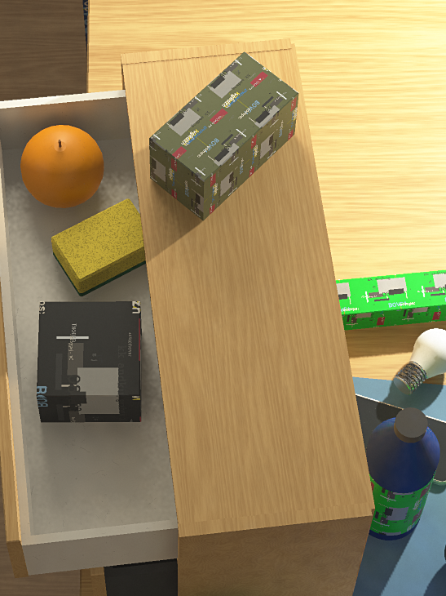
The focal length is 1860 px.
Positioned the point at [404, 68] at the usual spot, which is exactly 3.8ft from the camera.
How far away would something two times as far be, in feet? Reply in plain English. Going by the figure you gave, it's 7.6ft.
